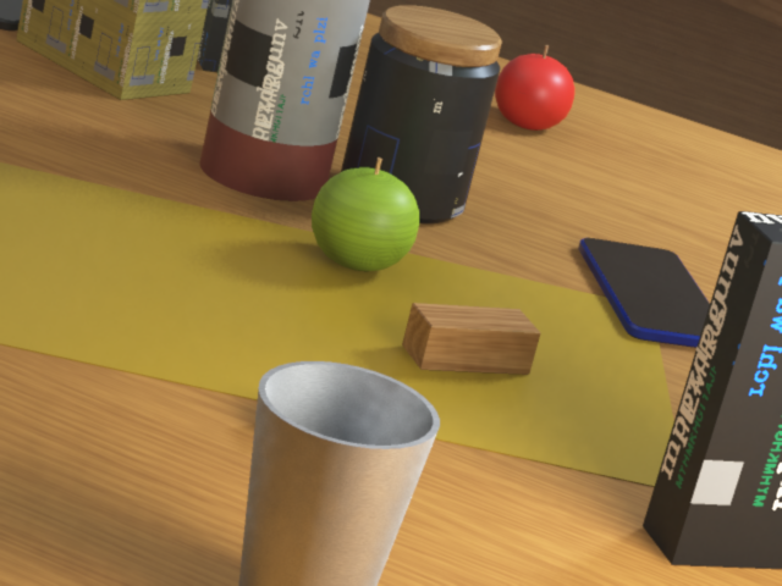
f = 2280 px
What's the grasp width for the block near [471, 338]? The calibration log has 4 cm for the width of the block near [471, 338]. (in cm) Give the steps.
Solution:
Actual size ≈ 4.0 cm (as stated)
No estimate is needed, so the answer is 4.0 cm.
